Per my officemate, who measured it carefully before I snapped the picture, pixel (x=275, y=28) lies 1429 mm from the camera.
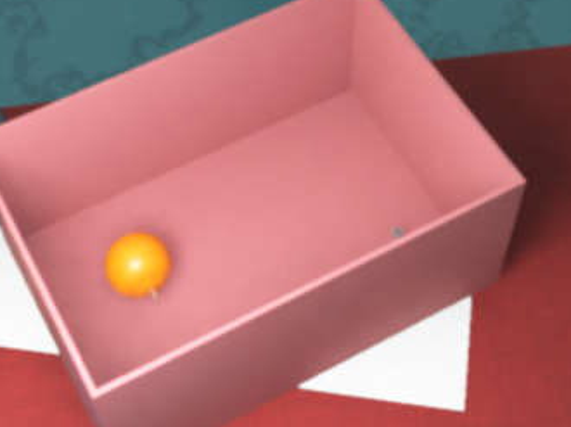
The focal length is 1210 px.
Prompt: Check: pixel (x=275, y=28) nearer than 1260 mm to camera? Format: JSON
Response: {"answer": false}

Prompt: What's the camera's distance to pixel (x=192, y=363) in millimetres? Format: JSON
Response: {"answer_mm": 1211}

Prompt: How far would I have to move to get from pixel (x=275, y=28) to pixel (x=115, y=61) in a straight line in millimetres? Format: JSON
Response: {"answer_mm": 1618}

